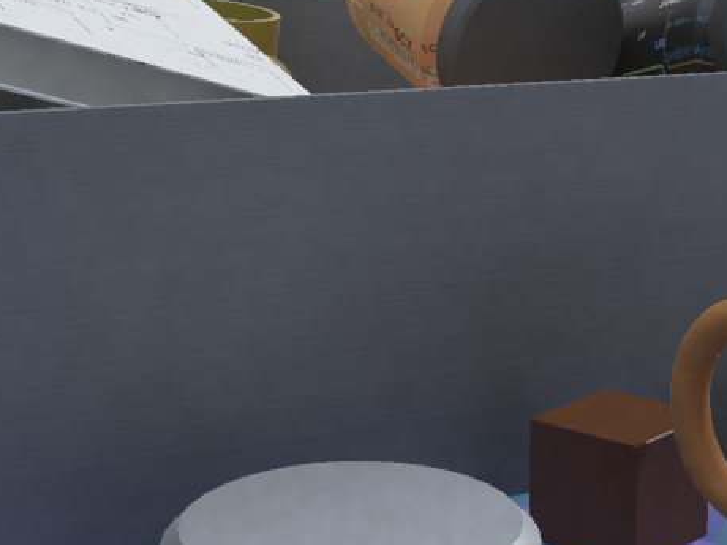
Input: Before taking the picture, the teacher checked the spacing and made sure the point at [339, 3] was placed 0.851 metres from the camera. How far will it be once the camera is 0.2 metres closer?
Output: That comes to 0.651 metres.
